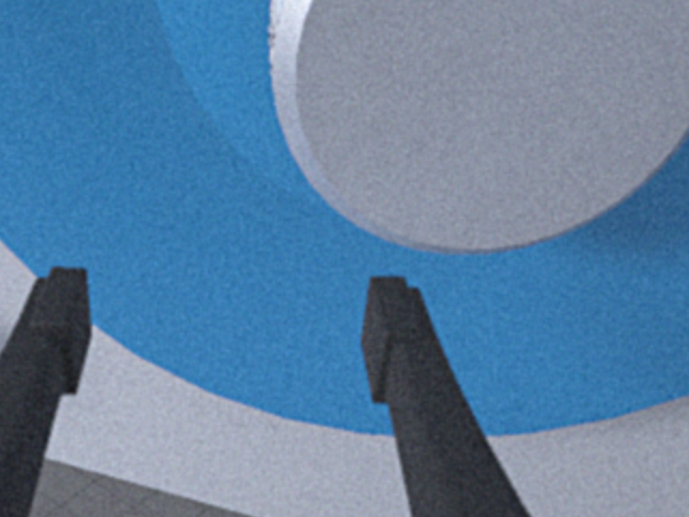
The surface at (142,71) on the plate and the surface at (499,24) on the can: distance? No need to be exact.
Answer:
About 8 cm apart.
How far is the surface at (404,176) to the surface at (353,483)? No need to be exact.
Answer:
I'd say 14 cm.
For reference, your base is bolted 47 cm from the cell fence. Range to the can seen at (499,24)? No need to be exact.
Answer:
Approximately 15 cm.
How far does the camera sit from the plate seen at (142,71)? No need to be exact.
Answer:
Maybe 18 cm.
